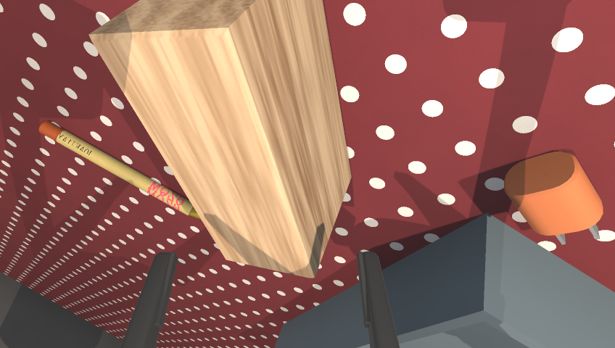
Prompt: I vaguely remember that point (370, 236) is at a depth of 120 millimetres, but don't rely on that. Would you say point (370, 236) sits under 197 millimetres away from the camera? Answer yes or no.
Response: no

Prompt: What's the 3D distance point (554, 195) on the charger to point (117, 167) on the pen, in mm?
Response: 262 millimetres

